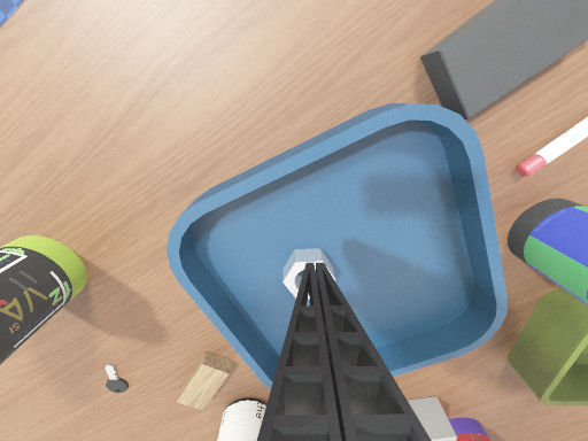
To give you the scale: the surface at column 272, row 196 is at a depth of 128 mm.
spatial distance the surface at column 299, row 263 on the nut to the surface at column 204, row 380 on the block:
114 mm.
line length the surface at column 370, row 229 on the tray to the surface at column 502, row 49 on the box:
86 mm.
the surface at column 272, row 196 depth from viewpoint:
128 mm.
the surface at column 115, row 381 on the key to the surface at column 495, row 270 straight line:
250 mm.
